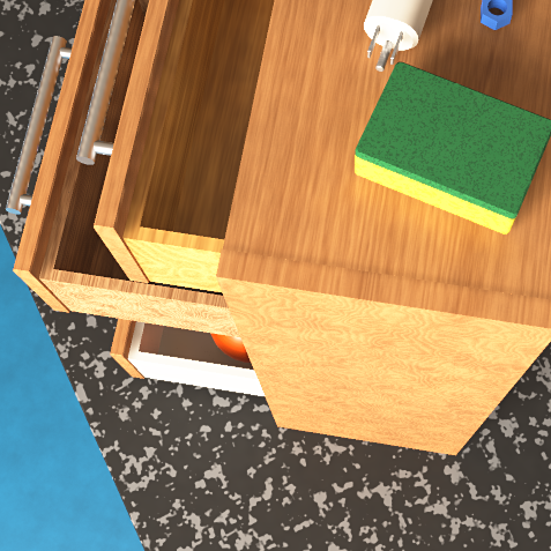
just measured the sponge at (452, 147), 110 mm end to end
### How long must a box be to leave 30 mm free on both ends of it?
170 mm.

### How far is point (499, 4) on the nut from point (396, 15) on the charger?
About 84 mm.

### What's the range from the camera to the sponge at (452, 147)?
About 605 mm.

